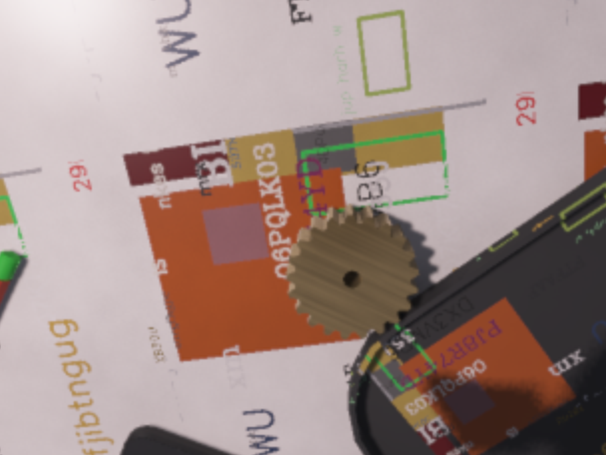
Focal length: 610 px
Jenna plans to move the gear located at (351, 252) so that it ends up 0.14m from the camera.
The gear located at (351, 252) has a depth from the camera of 0.225m.
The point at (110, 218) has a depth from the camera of 0.243m.
